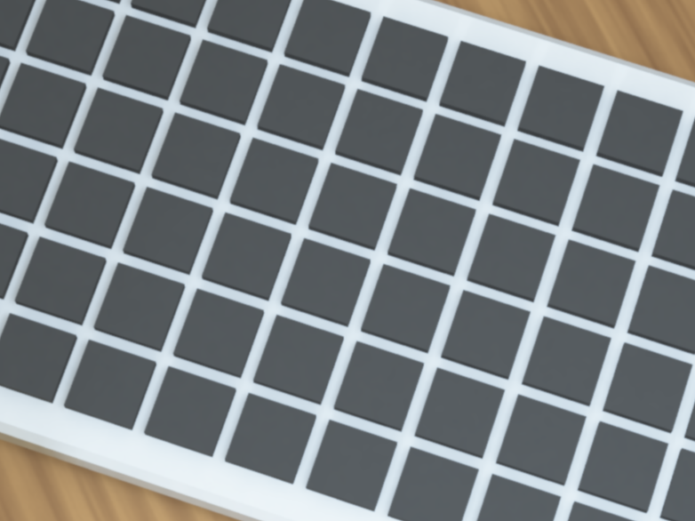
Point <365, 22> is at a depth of 55 cm.
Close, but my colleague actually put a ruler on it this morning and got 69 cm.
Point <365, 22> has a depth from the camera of 69 cm.
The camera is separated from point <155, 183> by 68 cm.
